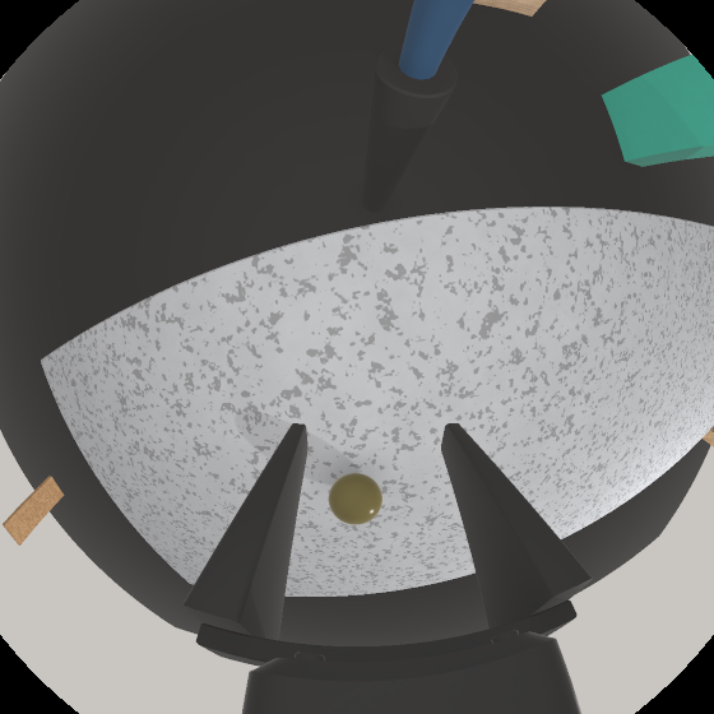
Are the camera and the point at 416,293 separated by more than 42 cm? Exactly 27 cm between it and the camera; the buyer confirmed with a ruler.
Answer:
No.
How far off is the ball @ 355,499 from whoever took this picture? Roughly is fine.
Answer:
28 cm.
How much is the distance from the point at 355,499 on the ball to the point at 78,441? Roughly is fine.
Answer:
56 cm.
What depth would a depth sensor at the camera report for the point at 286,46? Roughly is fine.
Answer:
58 cm.
